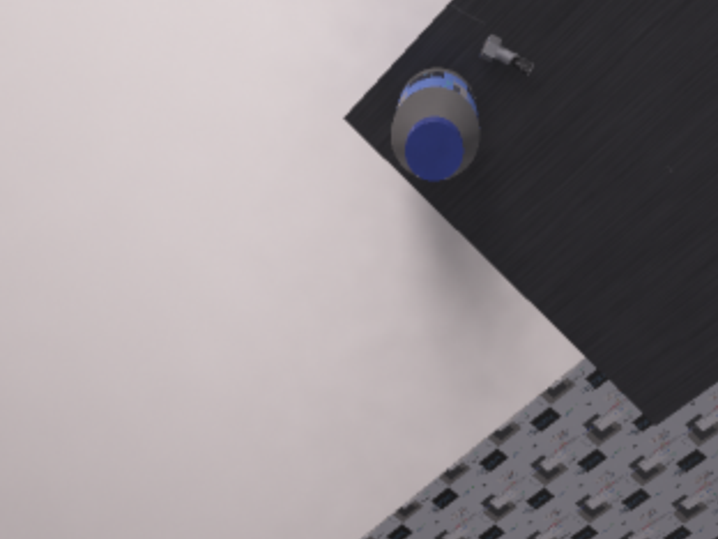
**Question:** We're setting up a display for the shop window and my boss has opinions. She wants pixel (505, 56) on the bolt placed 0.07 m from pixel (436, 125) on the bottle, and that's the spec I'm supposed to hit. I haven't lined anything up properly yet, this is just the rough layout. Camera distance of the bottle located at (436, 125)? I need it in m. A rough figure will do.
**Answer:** ~0.4 m.

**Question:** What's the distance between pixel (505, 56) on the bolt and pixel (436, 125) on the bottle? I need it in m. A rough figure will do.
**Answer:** ~0.11 m.

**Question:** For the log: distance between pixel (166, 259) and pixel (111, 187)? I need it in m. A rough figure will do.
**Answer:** ~0.06 m.

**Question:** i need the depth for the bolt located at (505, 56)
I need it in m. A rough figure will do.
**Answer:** ~0.48 m.

